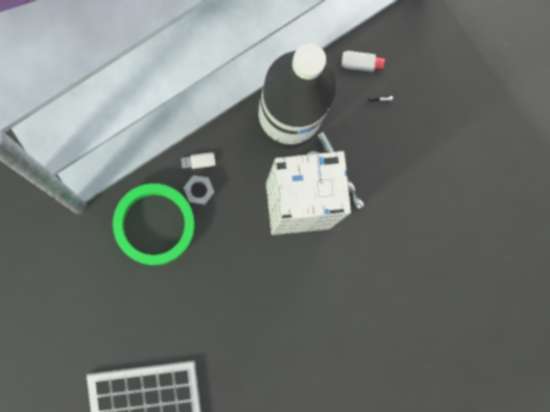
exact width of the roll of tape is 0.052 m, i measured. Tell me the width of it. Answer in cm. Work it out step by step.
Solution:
True size ≈ 5.2 cm (as stated)
No estimate is needed, so the answer is 5.2 cm.
